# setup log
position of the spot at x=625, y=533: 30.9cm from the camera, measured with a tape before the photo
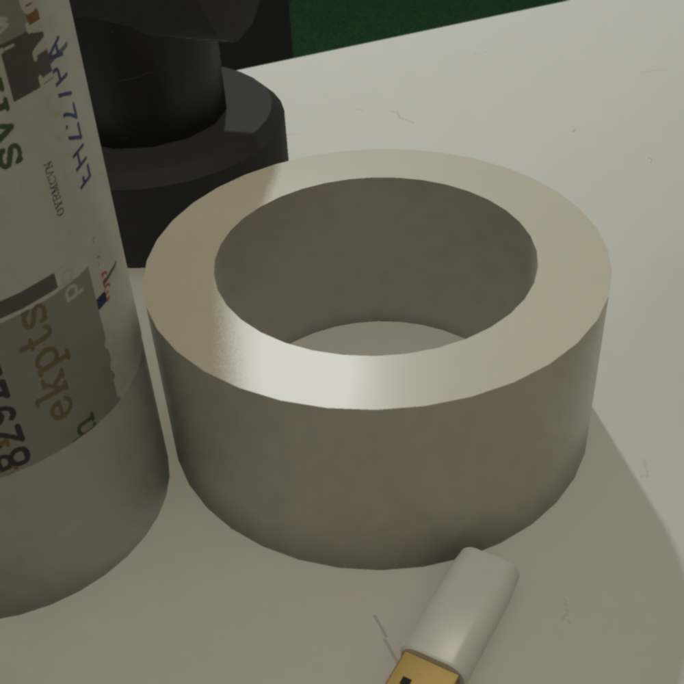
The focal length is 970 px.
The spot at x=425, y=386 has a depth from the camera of 26.7cm.
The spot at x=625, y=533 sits 30.9cm from the camera.
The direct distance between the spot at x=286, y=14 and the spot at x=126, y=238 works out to 271.9cm.
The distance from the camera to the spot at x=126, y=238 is 42.7cm.
